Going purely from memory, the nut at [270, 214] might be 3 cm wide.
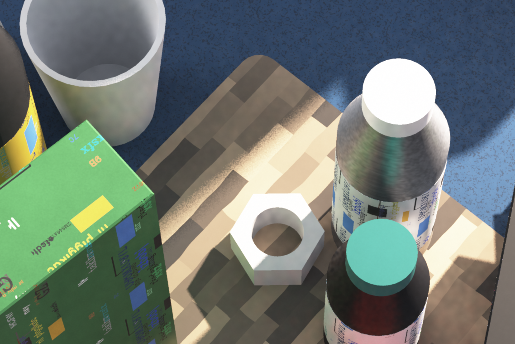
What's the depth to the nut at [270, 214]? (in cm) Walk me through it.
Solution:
Actual span ≈ 4.4 cm
Opposite edges: (230, 239), (323, 238)
Span in pixels = sqrt((323 - 230)^2 + (239 - 238)^2) = 93 px
Focal length ≈ 1940 px
Depth = focal length * actual span / span in pixels = 1940 * 4.4 / 93 = 91.8 cm
